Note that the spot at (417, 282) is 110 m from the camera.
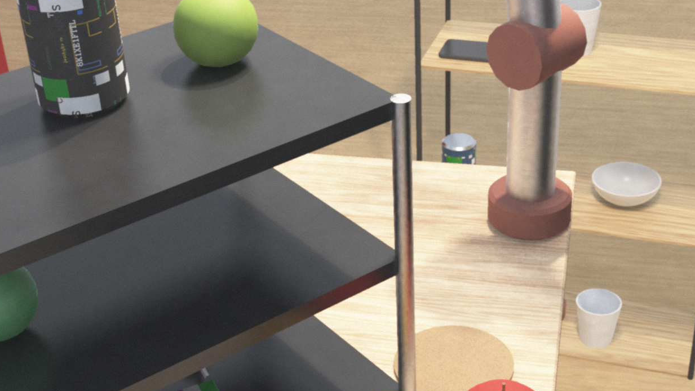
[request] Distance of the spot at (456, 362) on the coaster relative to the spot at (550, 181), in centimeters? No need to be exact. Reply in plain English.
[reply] They're about 24 centimeters apart.
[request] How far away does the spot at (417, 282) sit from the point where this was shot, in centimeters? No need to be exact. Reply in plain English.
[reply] About 108 centimeters, going by the photo. Is 110 m a typo?
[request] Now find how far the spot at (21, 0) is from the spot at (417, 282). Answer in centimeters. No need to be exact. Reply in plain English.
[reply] About 48 centimeters apart.
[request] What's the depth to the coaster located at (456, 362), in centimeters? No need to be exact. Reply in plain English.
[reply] 97 centimeters.
